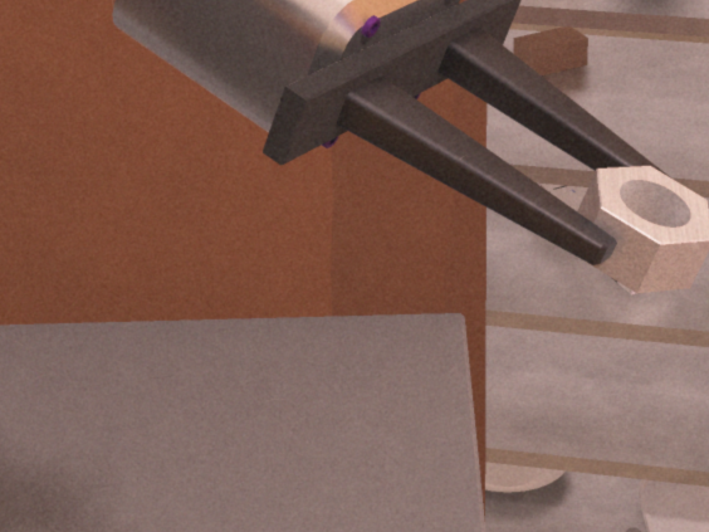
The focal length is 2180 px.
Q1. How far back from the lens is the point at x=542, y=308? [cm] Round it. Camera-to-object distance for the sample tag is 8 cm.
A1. It's 217 cm away.

